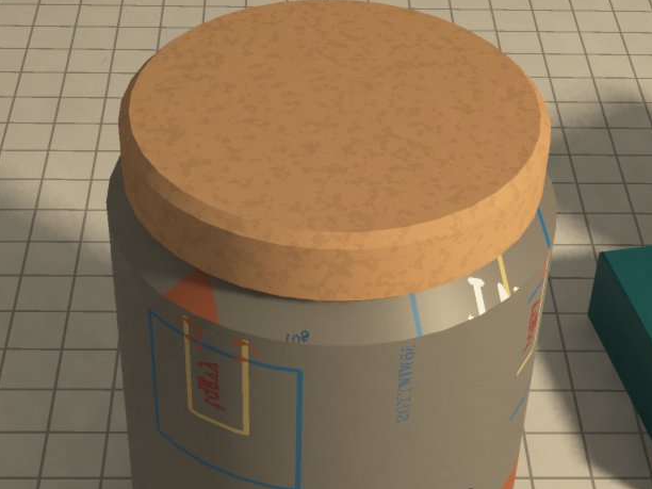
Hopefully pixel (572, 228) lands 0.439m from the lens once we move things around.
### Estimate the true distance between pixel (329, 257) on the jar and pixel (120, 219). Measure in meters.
around 0.048m

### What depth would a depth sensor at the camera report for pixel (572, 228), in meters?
around 0.423m

